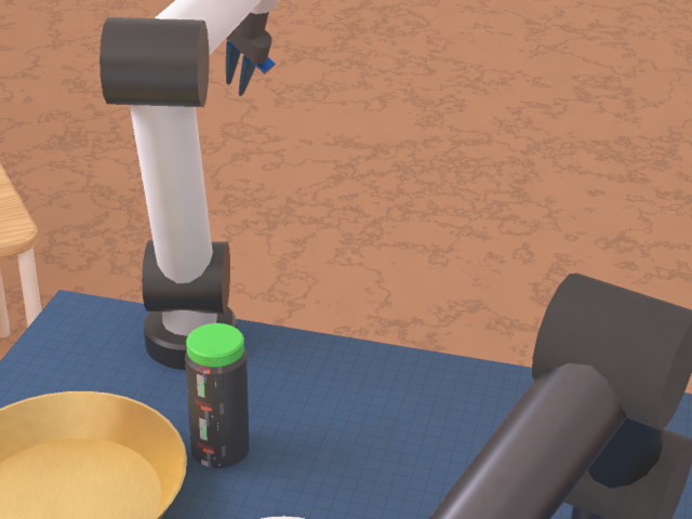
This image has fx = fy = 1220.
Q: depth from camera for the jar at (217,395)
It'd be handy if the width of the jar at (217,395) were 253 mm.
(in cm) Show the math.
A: True size ≈ 5.9 cm
Edges: (187, 397), (246, 393)
Size in pixels = sqrt((246 - 187)^2 + (397 - 393)^2) = 59 px
Depth = focal length * true size / size in pixels = 1220 * 5.9 / 59 = 122.0 cm
